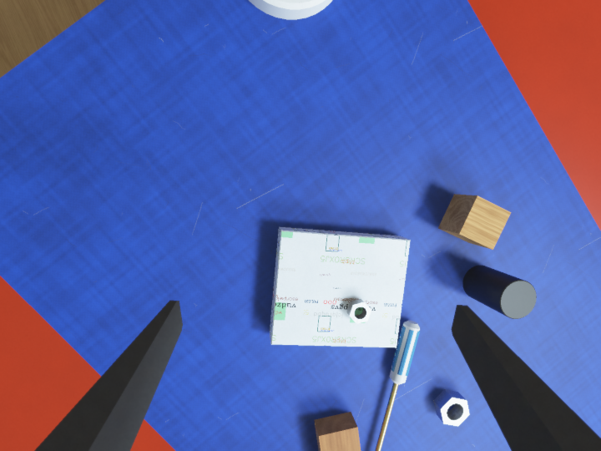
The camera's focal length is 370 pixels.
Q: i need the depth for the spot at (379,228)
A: Around 31.3cm
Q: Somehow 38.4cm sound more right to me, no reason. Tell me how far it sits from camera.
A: Around 31.3cm
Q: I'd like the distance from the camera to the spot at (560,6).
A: Around 31.1cm
